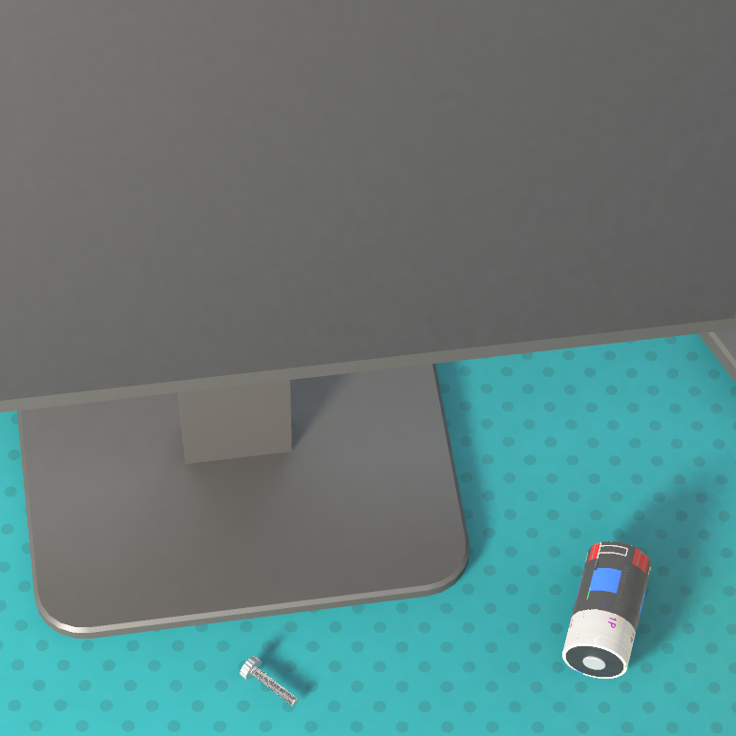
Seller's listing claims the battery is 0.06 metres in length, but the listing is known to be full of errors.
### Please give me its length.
0.07 metres

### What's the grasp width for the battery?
0.03 metres

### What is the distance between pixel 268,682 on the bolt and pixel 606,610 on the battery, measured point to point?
0.17 metres

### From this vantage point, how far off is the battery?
1.42 metres

